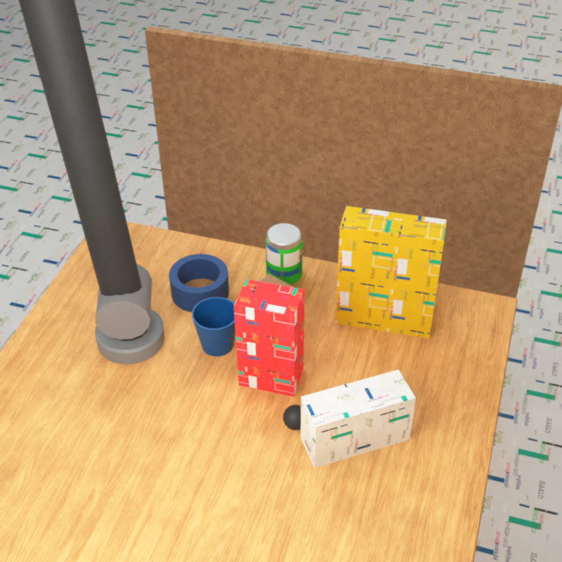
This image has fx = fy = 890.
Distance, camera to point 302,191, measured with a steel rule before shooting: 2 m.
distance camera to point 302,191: 2 m
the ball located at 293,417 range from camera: 1.4 m
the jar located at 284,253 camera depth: 1.6 m
